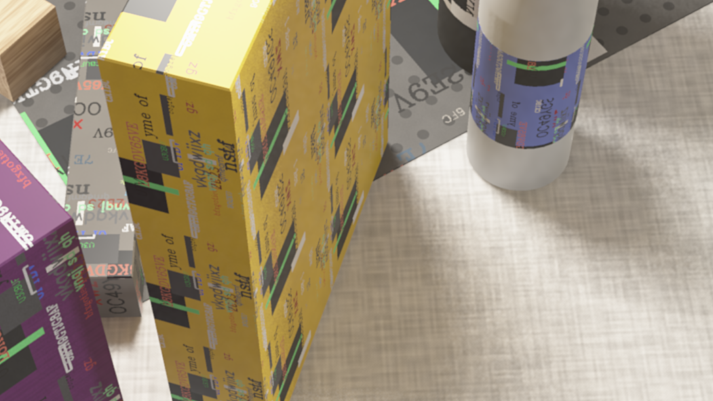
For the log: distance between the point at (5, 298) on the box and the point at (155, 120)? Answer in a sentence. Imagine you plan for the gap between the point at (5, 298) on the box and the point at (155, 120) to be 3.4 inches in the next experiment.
A straight line from the point at (5, 298) on the box to the point at (155, 120) would be 4.6 inches long.
